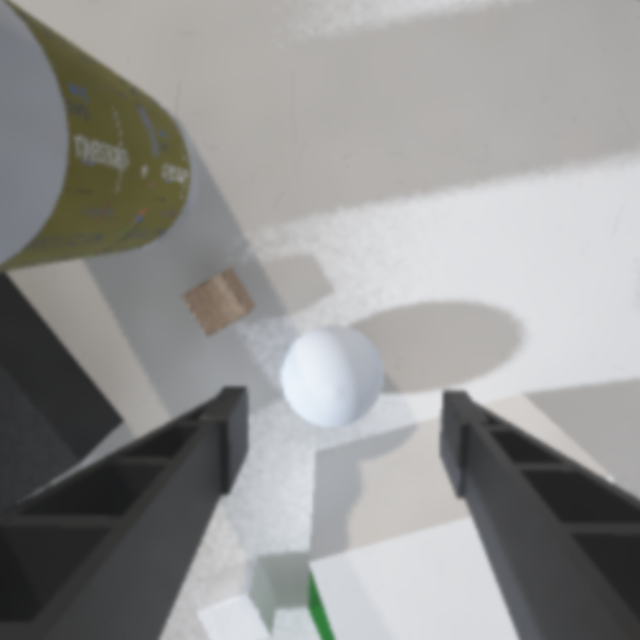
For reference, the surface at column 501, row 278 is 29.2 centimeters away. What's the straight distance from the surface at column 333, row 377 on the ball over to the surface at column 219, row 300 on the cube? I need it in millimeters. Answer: 76 mm
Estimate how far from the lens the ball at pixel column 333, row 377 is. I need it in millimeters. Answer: 249 mm
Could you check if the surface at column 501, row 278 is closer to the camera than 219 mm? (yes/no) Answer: no
